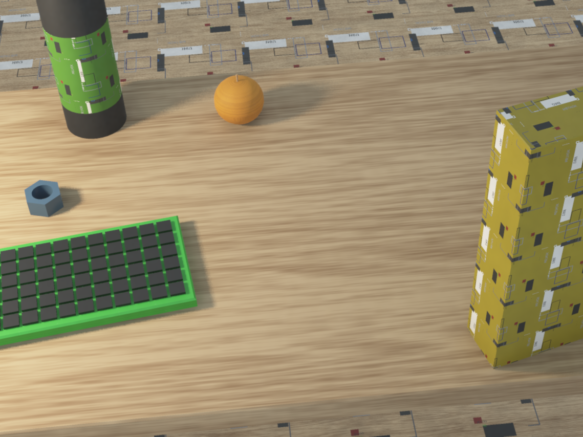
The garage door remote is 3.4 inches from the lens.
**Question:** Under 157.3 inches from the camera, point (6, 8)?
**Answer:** Yes

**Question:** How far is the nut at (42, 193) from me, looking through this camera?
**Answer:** Approx. 46.3 inches

